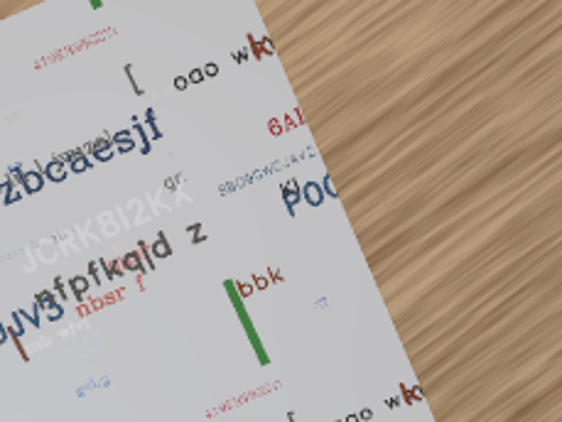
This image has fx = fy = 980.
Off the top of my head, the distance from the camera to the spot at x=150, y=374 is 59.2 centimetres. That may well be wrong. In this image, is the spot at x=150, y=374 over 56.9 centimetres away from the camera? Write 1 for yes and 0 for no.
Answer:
0
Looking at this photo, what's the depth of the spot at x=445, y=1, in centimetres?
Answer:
36.1 centimetres.
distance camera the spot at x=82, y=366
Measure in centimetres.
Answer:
38.3 centimetres.
